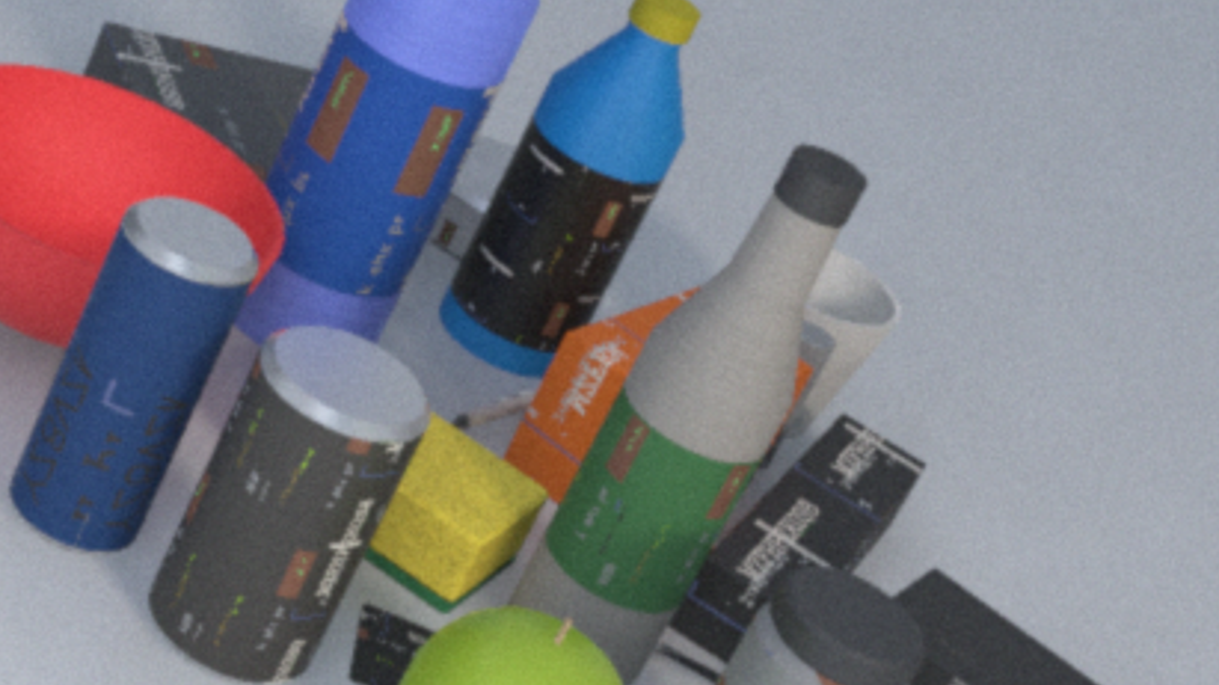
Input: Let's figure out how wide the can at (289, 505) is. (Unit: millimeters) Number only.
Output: 64
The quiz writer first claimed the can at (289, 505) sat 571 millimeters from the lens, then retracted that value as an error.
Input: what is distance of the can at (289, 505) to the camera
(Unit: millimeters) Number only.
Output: 1024
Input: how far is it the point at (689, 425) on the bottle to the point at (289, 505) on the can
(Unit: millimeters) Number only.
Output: 170
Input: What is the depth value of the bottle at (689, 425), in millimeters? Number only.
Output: 1095
